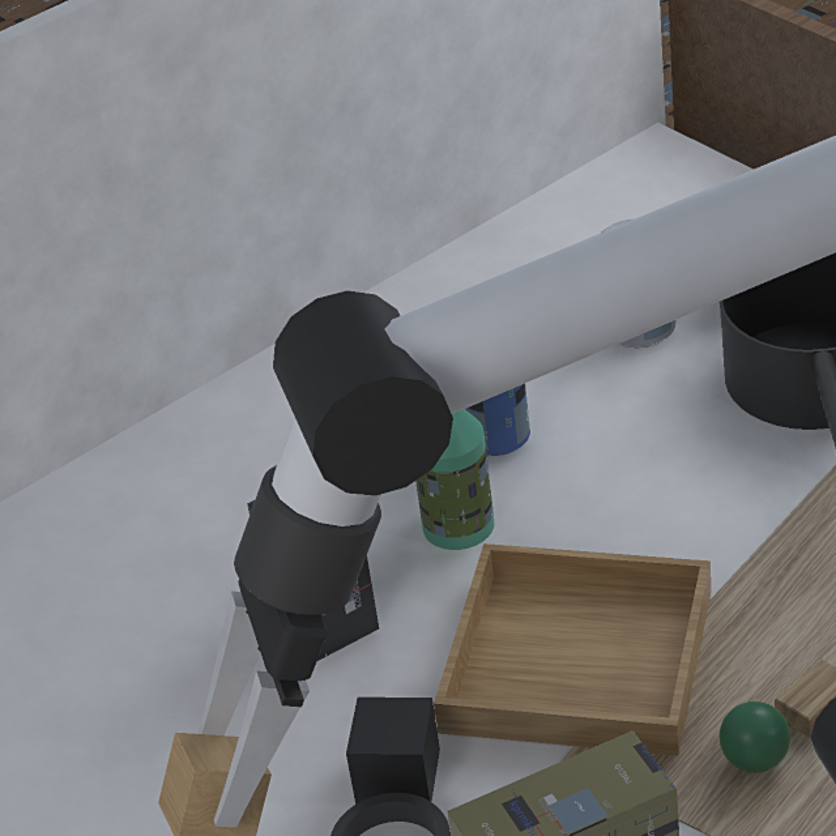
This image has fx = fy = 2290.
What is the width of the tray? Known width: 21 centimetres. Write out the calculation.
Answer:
Real span: about 21.0 cm, as given
There's nothing to calculate: the width is 21.0 cm.
